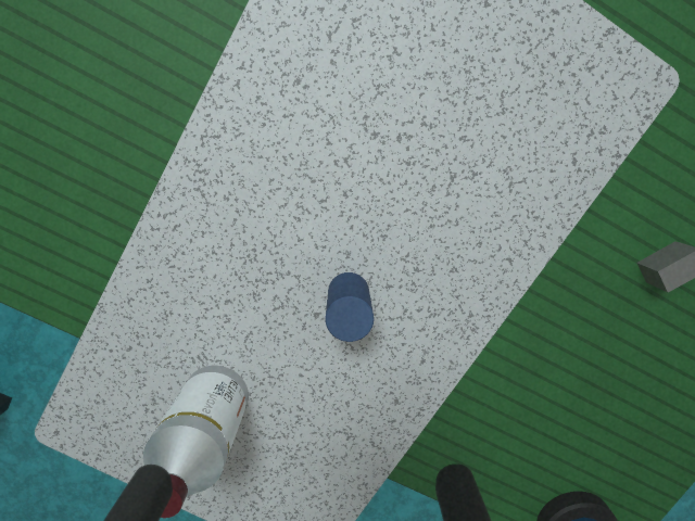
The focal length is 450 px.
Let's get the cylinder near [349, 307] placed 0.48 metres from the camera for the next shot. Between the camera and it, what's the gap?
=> 0.389 metres
